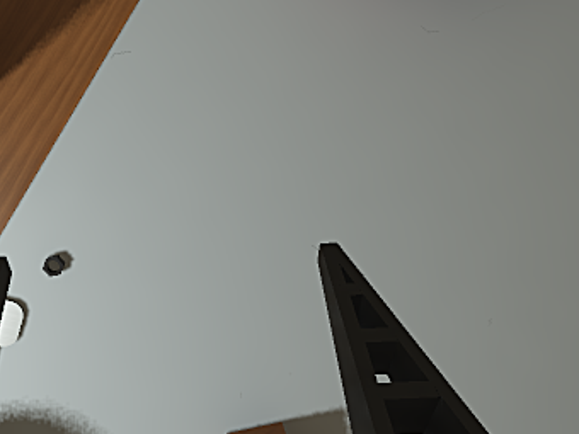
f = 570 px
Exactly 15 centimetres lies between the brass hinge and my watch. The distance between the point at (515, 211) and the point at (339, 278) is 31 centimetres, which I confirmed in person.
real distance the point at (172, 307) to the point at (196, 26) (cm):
20
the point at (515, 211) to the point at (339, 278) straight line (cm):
31
